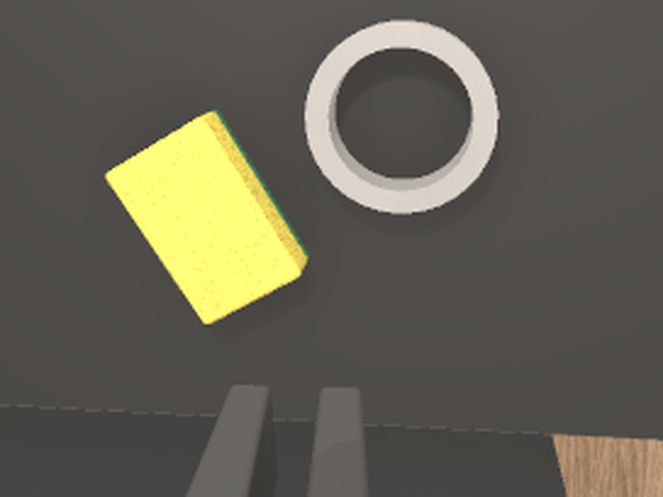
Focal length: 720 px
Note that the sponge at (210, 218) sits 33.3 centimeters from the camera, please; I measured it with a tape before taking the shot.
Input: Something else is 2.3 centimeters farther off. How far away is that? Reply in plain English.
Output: It works out to 35.6 centimeters.
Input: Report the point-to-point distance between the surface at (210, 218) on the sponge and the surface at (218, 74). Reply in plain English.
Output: Measured point to point, the surface at (210, 218) on the sponge and the surface at (218, 74) are 6.8 centimeters apart.
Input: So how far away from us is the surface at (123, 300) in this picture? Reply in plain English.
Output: The depth at the surface at (123, 300) is 38.5 centimeters.
